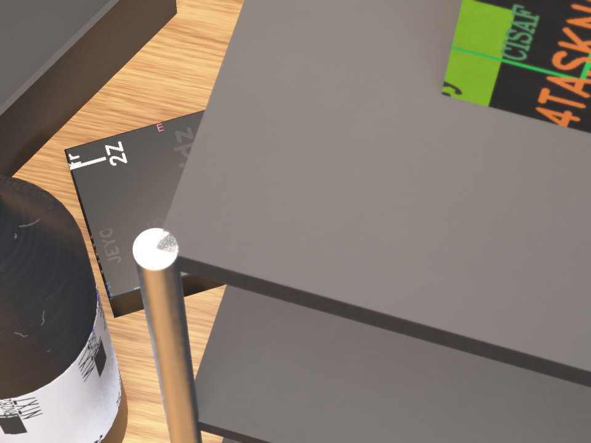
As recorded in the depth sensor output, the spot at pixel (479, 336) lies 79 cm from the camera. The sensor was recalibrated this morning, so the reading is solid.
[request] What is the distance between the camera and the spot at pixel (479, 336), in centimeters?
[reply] 79 cm
